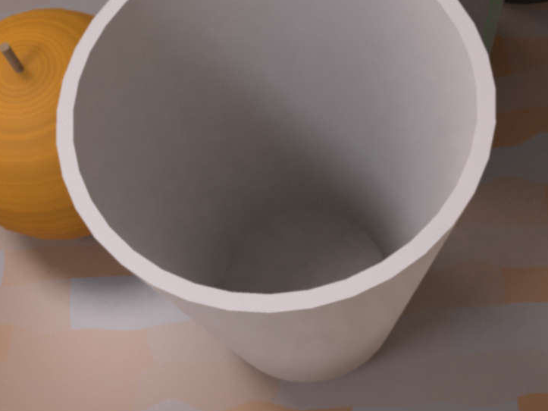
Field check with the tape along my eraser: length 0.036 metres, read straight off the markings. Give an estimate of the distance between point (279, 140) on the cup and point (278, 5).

0.05 metres

